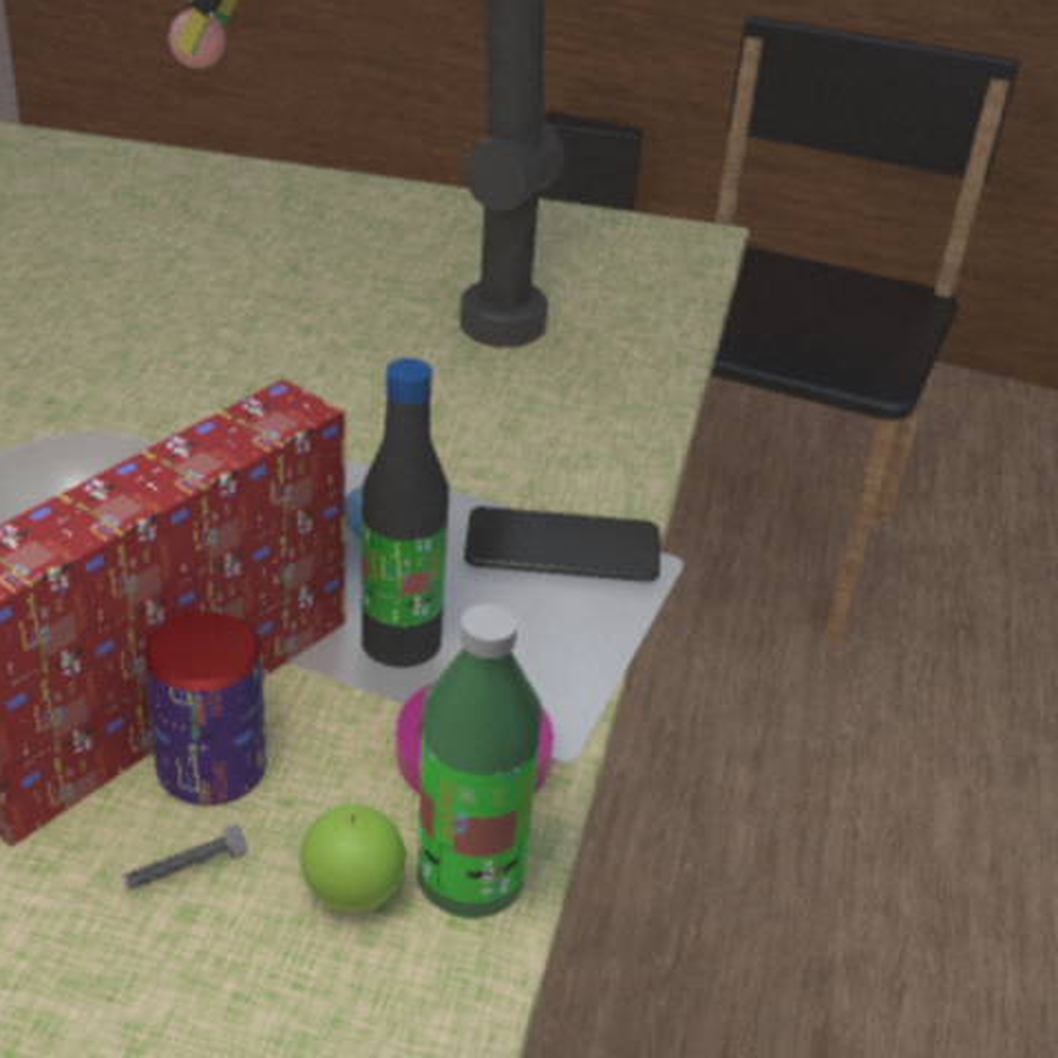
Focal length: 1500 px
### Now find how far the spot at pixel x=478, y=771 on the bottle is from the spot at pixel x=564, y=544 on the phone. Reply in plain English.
From the spot at pixel x=564, y=544 on the phone to the spot at pixel x=478, y=771 on the bottle it is 38.9 cm.

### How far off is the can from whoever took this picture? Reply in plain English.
The camera sees the can at a depth of 91.4 cm.

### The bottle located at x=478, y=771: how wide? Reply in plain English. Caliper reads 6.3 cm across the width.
The physical width of the bottle located at x=478, y=771 comes out to 6.3 cm.

